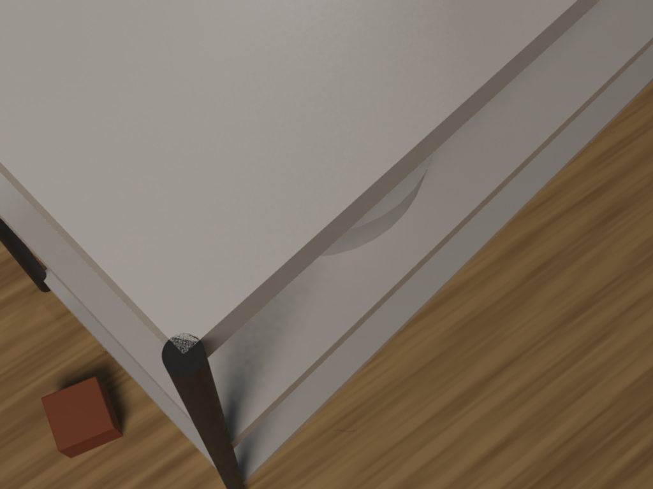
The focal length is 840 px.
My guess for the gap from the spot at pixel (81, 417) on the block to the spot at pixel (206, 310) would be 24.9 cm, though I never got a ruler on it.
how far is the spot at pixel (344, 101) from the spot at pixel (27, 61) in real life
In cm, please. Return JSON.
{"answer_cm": 7.3}
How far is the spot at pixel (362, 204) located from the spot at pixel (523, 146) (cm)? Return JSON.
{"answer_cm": 18.7}
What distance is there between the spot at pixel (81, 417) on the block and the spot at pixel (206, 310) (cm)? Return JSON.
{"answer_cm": 29.5}
